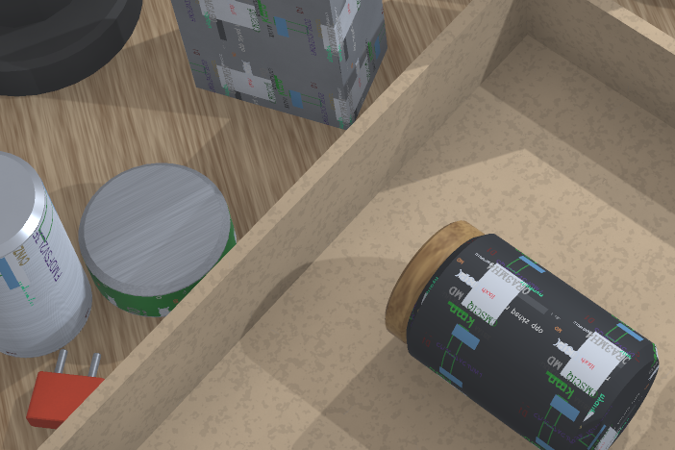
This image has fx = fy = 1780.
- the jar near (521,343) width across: 7.7 centimeters
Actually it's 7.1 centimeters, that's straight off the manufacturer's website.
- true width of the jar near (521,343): 7.1 centimeters
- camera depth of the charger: 89.1 centimeters
